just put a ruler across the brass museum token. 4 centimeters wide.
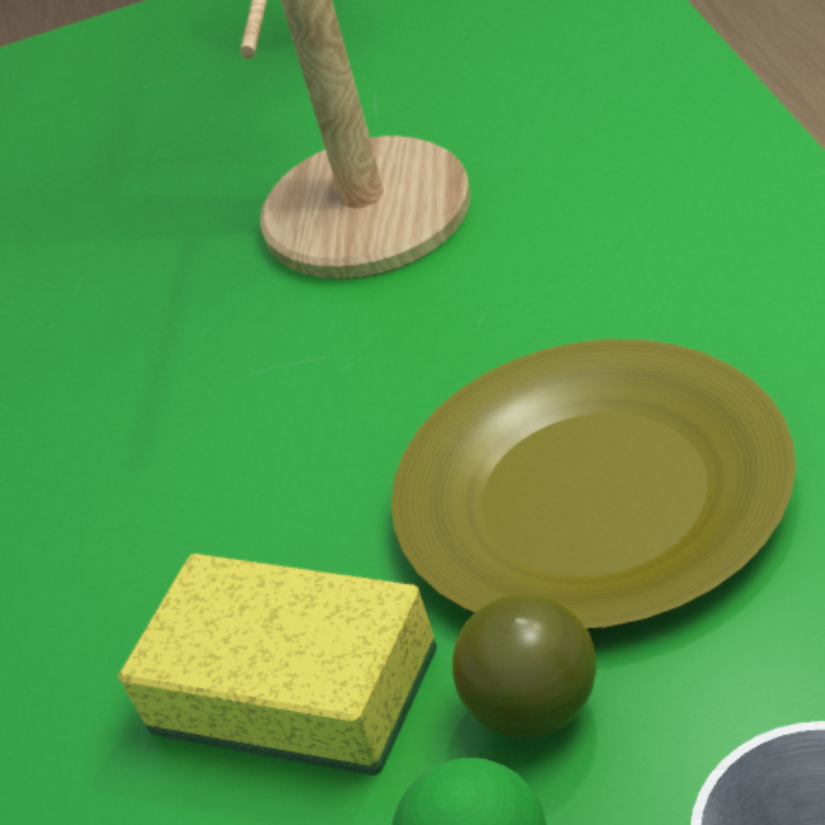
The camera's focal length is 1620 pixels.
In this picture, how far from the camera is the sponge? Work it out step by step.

Physical size: about 7.8 cm
Edges: (260, 754), (294, 568)
Size in the image = sqrt((294 - 260)^2 + (754 - 568)^2) = 189 px
Depth = focal length * physical size / size in the image = 1620 * 7.8 / 189 = 66.9 cm
